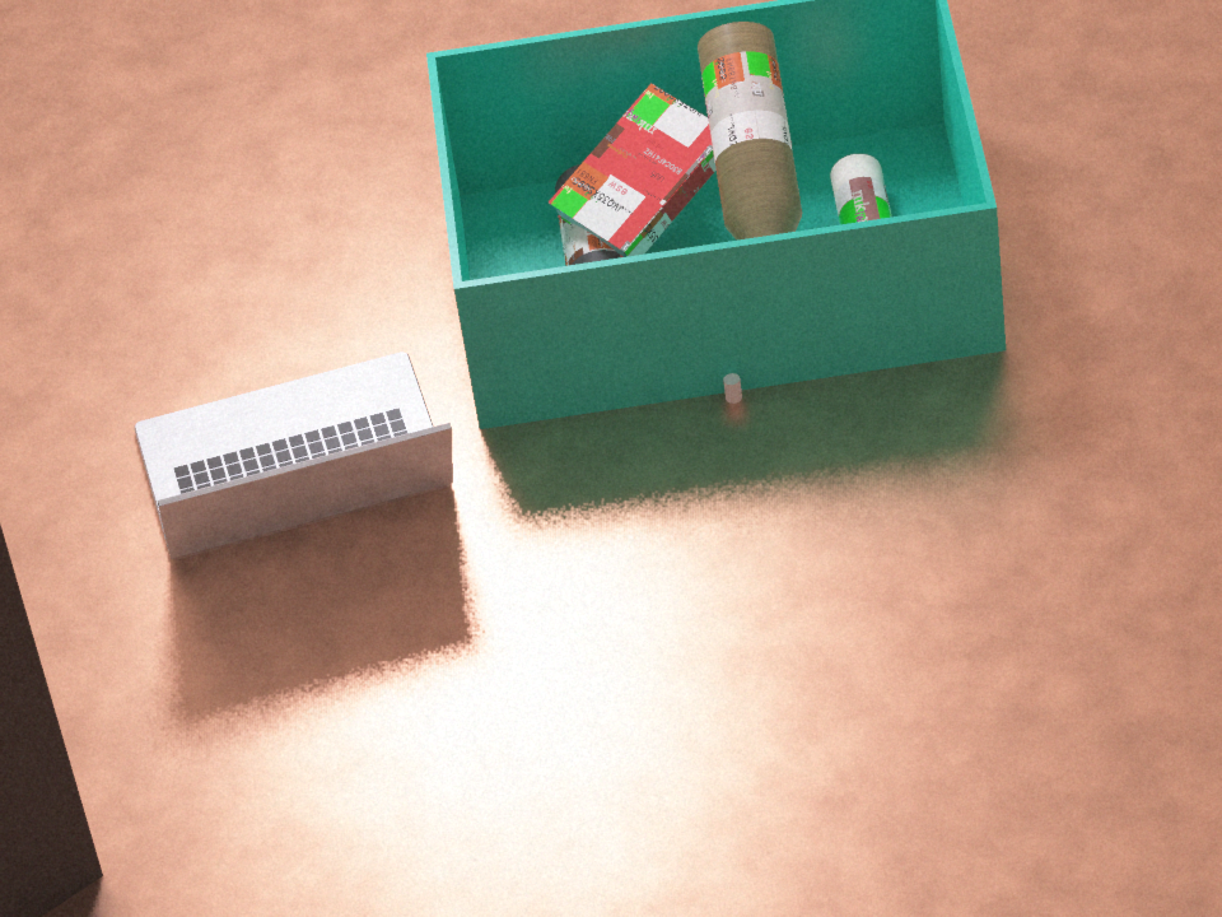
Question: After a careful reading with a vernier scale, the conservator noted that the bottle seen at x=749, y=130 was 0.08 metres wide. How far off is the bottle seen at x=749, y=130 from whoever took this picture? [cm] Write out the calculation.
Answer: Real size = 8.0 cm (as stated)
Opposite edges: (710, 135), (787, 123)
Apparent size = sqrt((787 - 710)**2 + (135 - 123)**2) = 78 px
Focal length ~ 4670 px
Depth = focal length * real size / apparent size = 4670 * 8.0 / 78 = 479.0 cm
